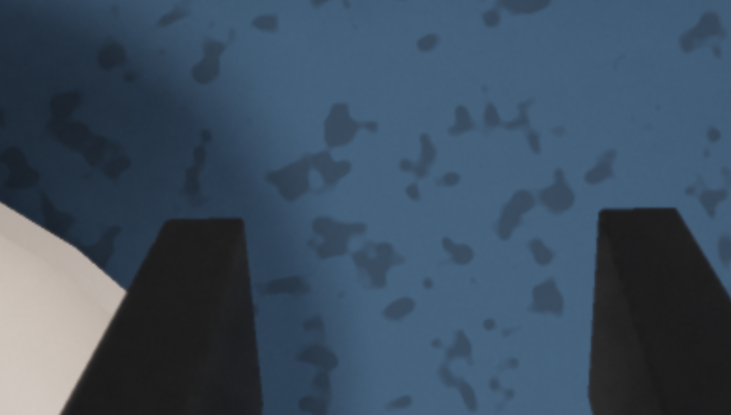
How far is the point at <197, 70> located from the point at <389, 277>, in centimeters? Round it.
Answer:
4 cm
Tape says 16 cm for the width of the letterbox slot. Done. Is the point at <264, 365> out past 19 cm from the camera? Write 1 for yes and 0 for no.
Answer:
0
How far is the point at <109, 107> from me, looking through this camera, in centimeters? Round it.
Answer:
15 cm
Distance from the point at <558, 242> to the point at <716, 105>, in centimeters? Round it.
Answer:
3 cm
